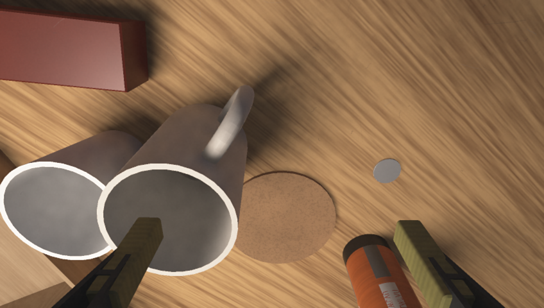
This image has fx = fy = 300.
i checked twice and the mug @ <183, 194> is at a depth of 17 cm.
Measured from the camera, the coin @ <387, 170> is 19 cm away.
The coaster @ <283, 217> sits 20 cm from the camera.
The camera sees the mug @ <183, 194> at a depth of 17 cm.
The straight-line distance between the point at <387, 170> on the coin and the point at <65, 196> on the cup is 18 cm.
